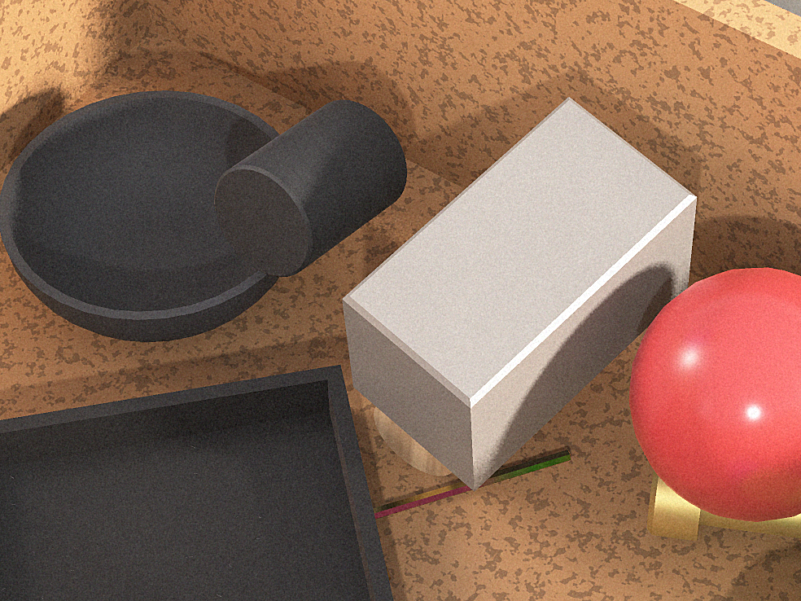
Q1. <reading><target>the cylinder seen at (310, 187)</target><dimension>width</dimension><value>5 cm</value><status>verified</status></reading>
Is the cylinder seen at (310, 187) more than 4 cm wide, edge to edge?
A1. Yes.

